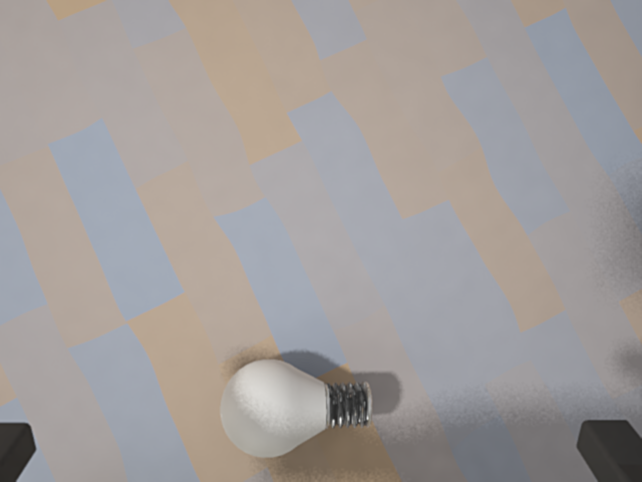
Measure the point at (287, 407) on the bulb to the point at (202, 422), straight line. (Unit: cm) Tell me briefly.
Around 3.9 centimetres, point to point.

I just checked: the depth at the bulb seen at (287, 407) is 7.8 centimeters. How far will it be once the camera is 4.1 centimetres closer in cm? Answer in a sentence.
It works out to 3.7 centimetres.

